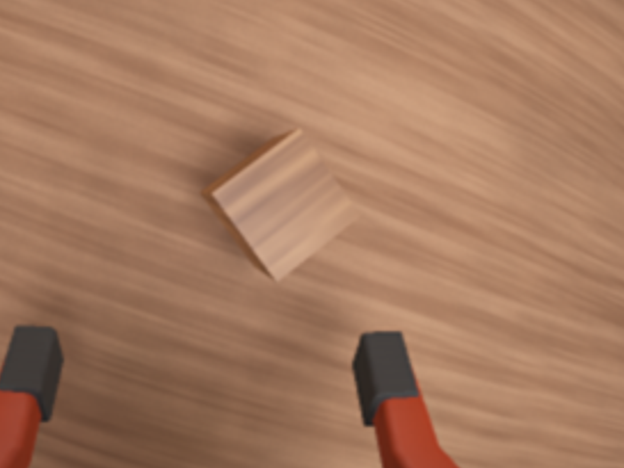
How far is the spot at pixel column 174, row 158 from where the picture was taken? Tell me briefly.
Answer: About 15 cm.
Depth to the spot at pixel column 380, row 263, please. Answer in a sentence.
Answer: It's 17 cm away.
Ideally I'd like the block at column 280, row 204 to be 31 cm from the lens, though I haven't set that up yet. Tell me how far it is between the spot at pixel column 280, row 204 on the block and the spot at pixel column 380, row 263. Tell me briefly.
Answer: Approximately 5 cm.
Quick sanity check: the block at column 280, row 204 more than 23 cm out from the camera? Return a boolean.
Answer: false
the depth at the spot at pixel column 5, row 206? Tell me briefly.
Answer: 14 cm.
